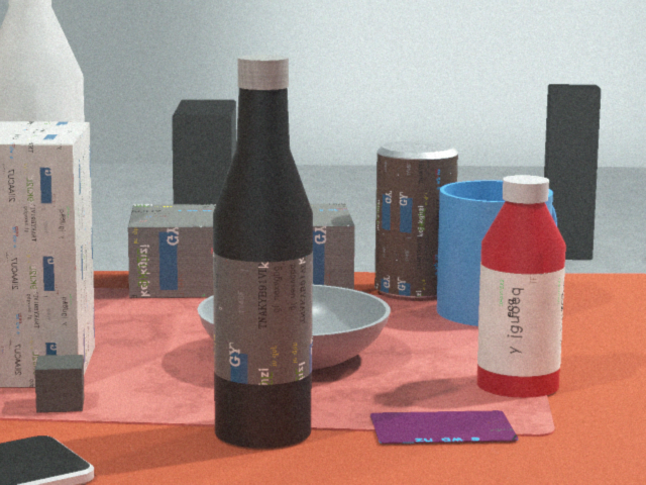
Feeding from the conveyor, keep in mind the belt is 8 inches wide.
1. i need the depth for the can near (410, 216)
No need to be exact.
Somewhere near 49 inches.
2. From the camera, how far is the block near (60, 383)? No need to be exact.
That's 39 inches.
